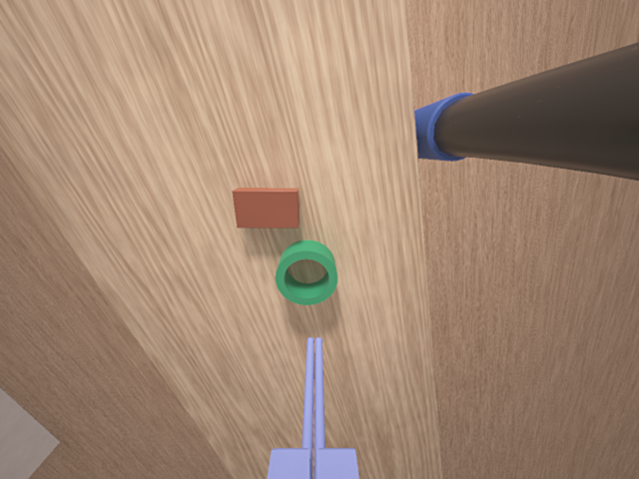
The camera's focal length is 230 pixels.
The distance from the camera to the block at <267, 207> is 13.9 inches.
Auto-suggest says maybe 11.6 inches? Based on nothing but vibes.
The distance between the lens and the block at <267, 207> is 13.9 inches.
